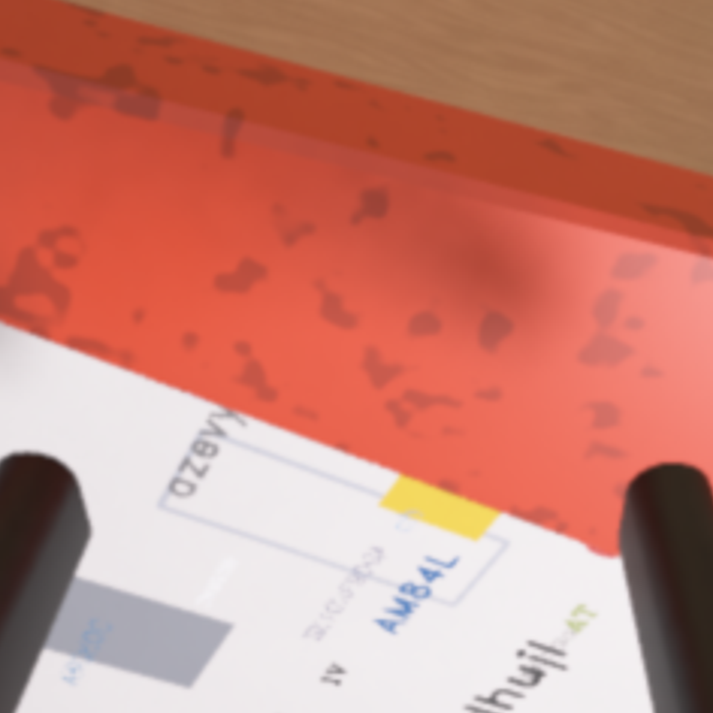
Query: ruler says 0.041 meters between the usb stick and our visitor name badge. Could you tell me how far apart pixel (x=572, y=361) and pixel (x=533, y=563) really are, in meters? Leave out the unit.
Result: 0.046
